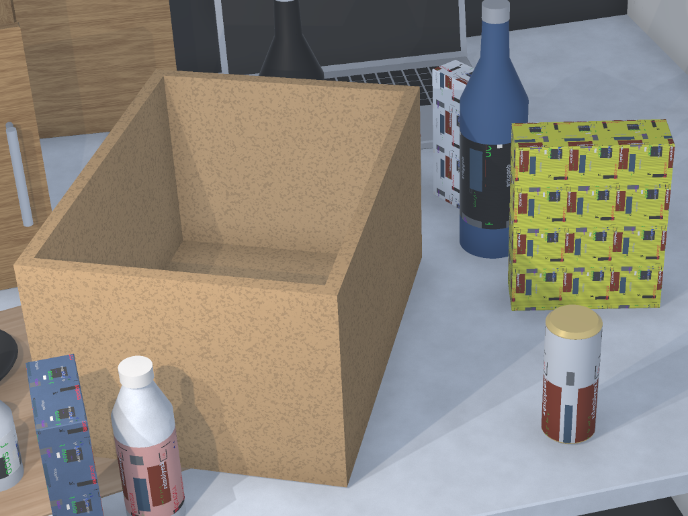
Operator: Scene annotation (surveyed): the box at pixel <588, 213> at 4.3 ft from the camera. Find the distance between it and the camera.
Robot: 4.3 ft
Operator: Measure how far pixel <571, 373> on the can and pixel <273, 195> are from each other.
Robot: Approx. 1.3 ft
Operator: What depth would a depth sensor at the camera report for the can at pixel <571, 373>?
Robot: Approx. 3.8 ft
